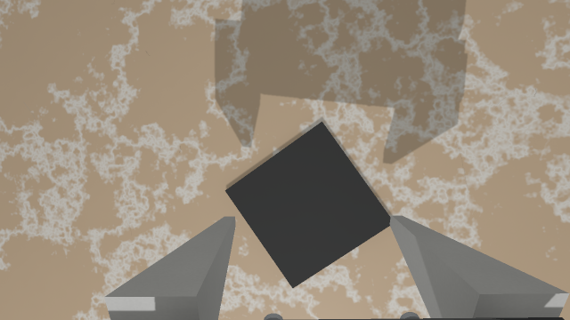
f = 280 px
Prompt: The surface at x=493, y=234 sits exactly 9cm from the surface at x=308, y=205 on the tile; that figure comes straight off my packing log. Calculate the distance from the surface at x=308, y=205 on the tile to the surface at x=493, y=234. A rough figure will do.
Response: 9cm

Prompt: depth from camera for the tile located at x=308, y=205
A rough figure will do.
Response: 14cm

